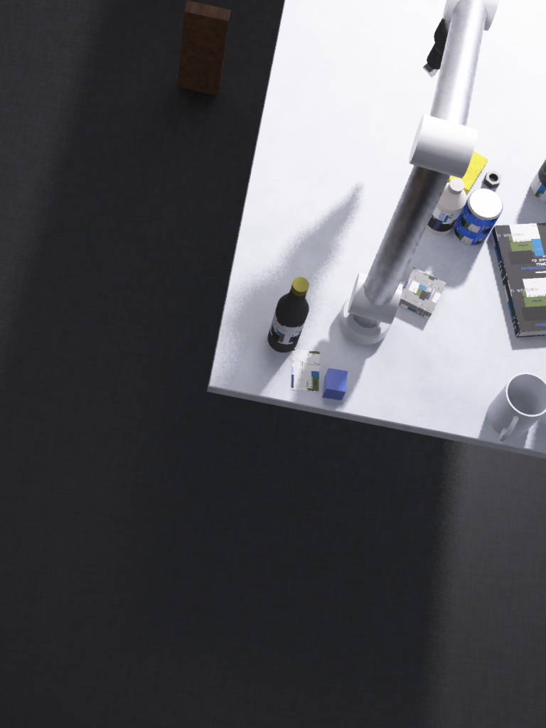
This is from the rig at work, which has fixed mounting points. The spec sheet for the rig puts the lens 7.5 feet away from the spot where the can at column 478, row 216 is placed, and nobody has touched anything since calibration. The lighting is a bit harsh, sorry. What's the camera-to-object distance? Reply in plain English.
That's 7.5 feet.
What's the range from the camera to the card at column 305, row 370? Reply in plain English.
7.3 feet.
